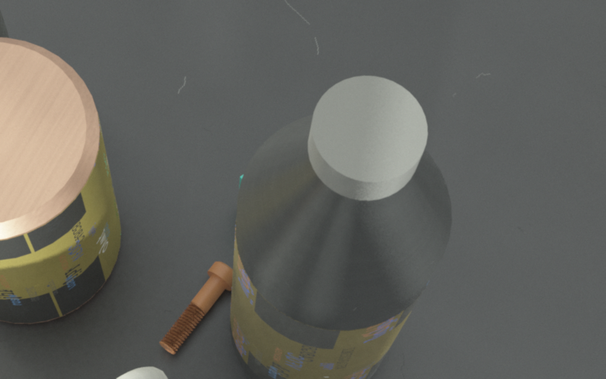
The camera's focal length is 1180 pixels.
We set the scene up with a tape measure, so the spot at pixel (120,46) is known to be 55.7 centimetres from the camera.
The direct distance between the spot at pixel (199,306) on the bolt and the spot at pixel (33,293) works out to 7.4 centimetres.
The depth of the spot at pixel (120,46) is 55.7 centimetres.
